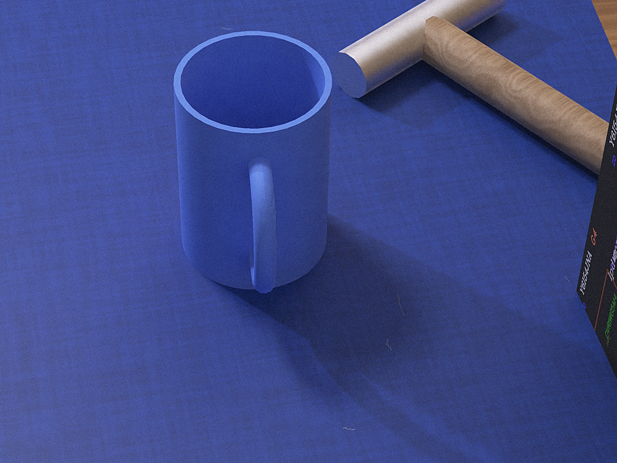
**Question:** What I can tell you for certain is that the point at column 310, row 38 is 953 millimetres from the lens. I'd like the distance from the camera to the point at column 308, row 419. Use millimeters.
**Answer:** 755 millimetres.

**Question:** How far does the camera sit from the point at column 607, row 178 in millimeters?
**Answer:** 748 millimetres.

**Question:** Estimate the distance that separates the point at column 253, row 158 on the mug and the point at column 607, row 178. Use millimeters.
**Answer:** 162 millimetres.

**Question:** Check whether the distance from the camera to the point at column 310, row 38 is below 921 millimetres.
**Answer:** No.

